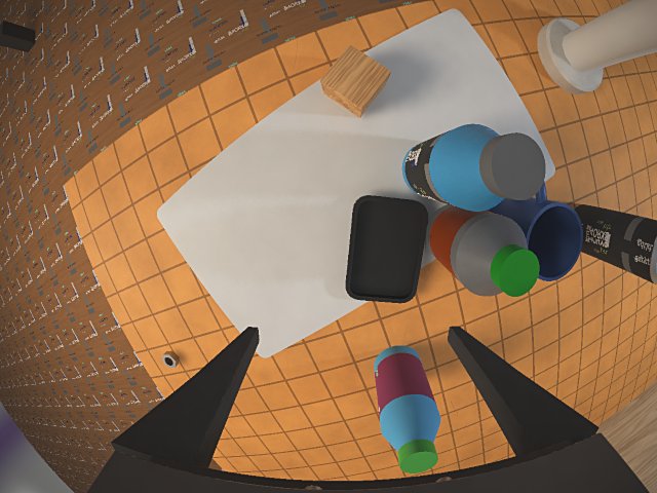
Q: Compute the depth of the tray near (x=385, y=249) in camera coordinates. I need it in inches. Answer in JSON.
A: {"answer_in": 11}
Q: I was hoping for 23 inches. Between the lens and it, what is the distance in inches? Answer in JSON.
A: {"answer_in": 11}
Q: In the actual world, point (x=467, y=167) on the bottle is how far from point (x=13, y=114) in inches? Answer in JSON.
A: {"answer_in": 84.8}
